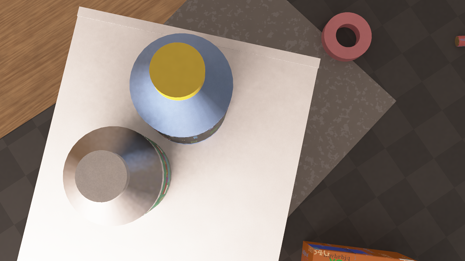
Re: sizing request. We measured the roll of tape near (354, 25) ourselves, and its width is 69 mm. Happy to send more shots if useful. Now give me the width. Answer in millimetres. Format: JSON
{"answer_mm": 69}
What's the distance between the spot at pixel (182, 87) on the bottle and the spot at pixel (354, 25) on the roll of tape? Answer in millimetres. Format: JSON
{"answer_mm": 530}
